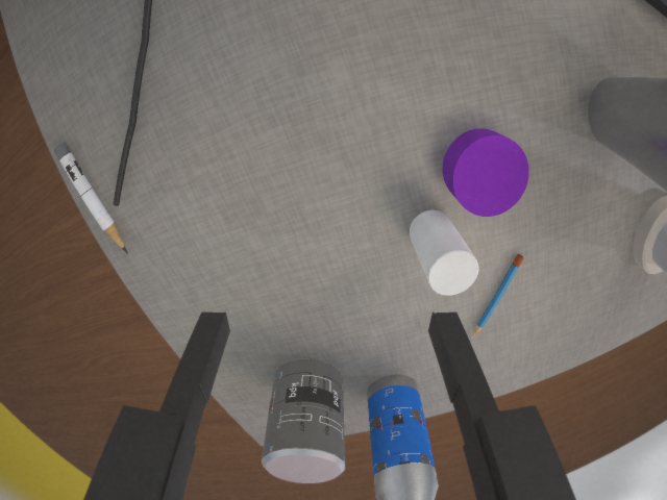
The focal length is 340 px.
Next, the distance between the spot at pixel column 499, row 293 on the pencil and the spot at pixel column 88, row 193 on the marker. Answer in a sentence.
They're about 37.3 centimeters apart.
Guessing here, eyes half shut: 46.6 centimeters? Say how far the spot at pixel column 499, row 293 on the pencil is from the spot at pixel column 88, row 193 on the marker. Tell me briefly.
Roughly 37.3 centimeters in a straight line.
